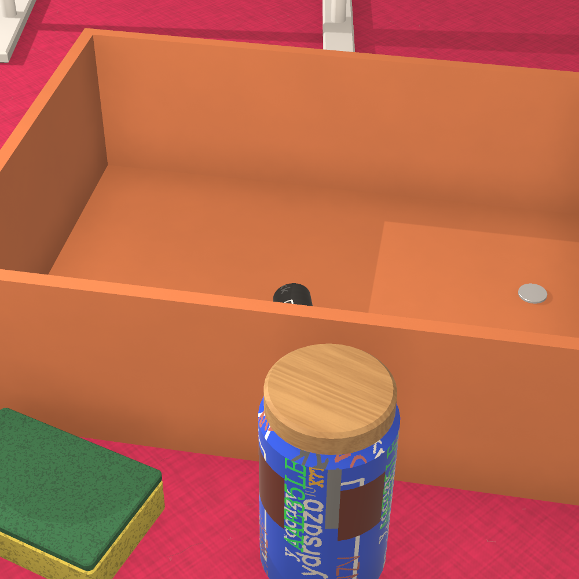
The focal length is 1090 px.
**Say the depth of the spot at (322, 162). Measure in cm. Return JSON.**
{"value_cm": 86.4}

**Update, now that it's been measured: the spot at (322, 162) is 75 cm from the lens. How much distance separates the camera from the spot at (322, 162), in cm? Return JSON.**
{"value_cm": 75}

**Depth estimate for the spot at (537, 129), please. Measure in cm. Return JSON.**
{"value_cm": 70.6}

